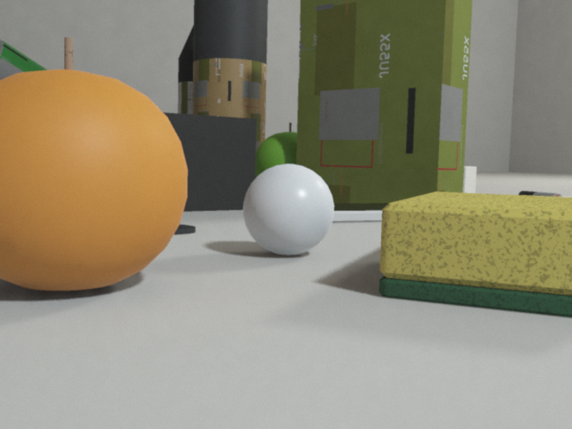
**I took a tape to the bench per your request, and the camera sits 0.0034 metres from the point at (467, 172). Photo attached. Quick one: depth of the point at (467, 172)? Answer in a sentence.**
About 0.7 metres, going by the photo. Is 0.0034 metres a typo?

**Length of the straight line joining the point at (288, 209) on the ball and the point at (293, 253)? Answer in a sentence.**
That's roughly 0.023 metres.

